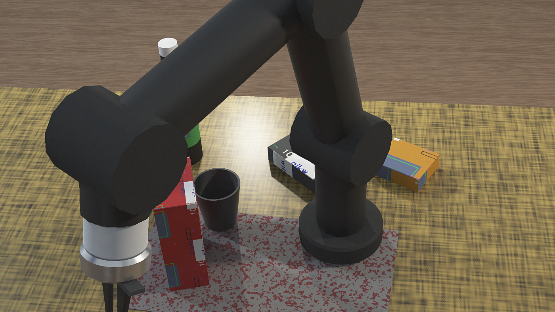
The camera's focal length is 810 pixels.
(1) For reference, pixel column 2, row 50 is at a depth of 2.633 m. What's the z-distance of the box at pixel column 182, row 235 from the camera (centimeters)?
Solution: 98.7
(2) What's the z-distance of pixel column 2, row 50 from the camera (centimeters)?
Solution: 263.3
